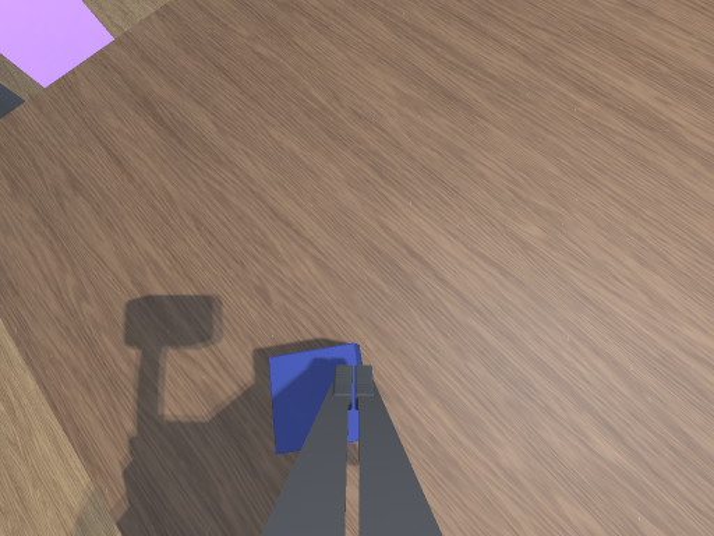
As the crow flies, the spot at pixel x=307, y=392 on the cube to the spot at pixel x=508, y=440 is 0.138 metres.
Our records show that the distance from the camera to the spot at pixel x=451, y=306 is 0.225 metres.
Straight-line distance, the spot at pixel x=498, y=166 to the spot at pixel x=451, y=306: 0.127 metres.
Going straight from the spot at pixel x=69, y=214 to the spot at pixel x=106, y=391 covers 0.165 metres.
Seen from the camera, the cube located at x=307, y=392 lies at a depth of 0.168 metres.
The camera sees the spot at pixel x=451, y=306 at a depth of 0.225 metres.
